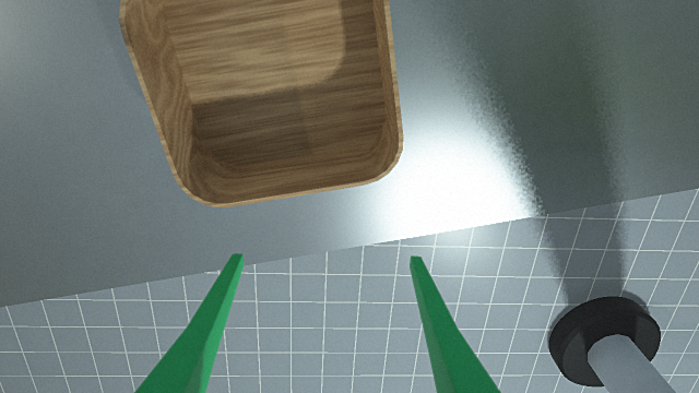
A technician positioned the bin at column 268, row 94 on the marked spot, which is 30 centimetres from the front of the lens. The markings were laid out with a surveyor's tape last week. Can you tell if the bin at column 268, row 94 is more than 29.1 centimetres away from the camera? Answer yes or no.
Yes.
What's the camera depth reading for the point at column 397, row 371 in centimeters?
About 42.6 centimetres.
